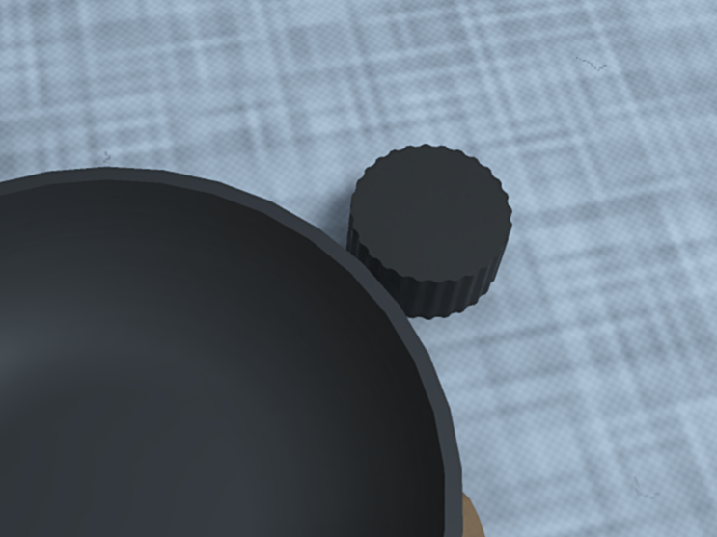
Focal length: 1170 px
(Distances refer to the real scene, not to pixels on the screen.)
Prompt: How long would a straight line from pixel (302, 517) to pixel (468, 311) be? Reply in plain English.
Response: 5.8 cm or so.

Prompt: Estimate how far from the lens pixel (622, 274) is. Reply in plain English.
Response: 25.1 cm.

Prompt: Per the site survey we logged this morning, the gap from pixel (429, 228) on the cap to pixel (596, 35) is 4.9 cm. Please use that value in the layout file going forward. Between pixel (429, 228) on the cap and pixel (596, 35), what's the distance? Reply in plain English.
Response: 4.9 cm

